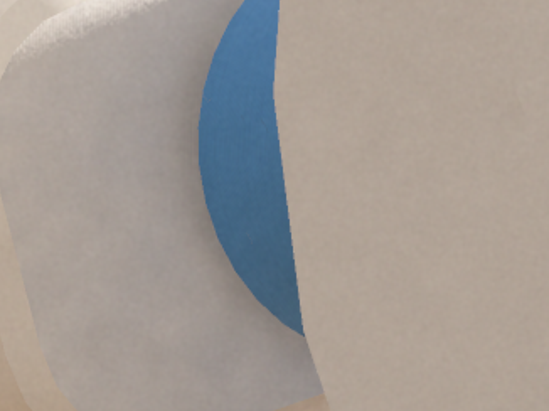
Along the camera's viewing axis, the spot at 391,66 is 60.2 cm out.
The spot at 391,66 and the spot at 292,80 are 2.3 cm apart.
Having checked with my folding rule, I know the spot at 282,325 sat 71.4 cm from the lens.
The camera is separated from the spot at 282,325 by 71.4 cm.
